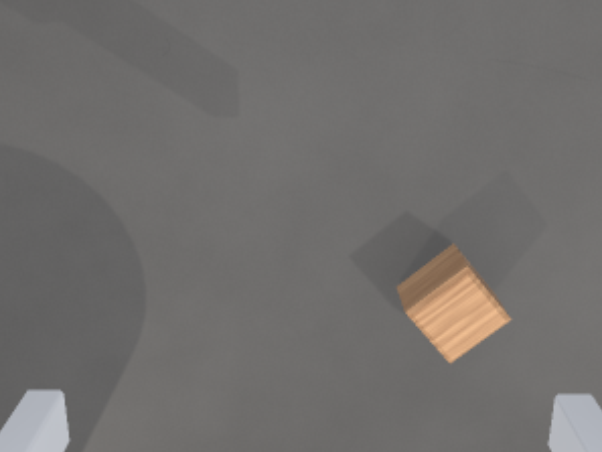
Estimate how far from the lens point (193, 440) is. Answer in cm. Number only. 25.4
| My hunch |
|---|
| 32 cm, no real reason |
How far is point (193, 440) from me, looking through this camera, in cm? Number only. 25.4
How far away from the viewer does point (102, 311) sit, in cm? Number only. 23.9
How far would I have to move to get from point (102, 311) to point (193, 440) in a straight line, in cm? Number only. 5.3
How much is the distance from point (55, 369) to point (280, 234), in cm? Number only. 8.4
